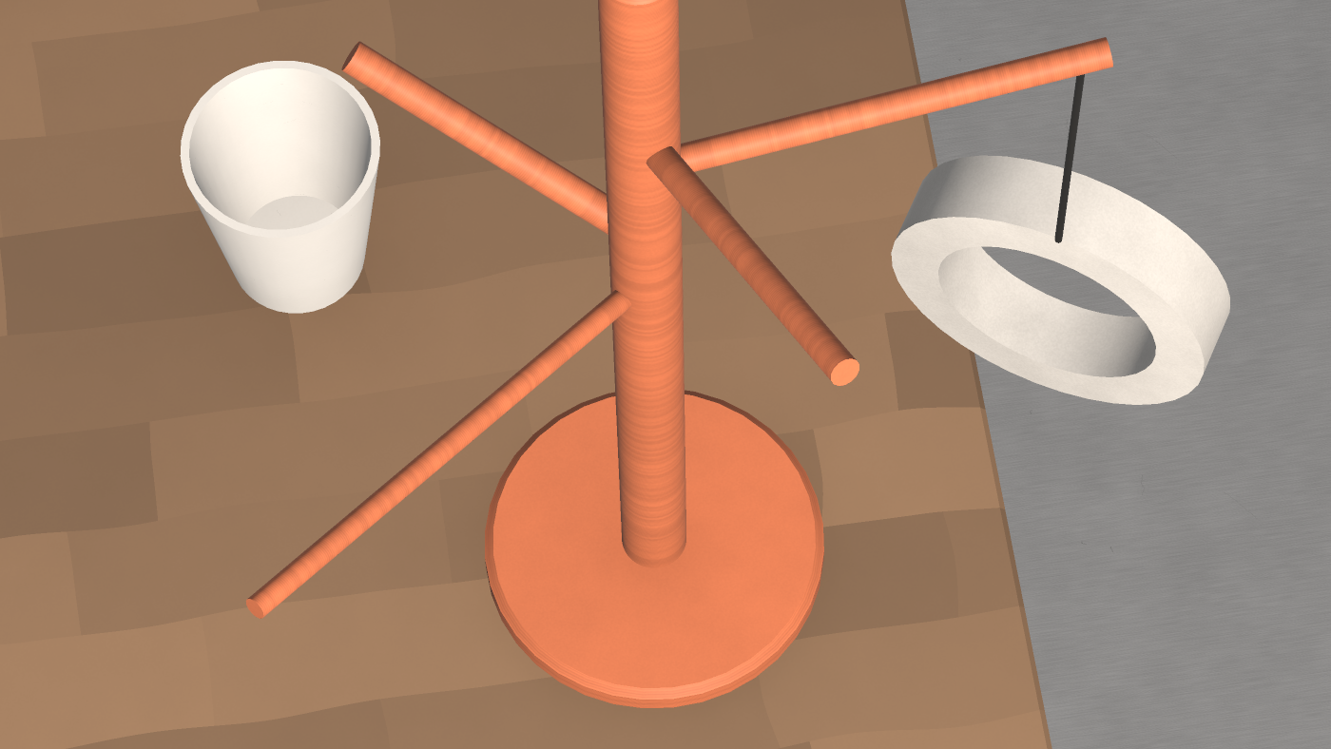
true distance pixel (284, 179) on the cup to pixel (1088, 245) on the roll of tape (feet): 1.1
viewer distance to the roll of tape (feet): 5.2
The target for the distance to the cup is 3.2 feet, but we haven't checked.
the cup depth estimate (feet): 5.9
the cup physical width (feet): 0.2
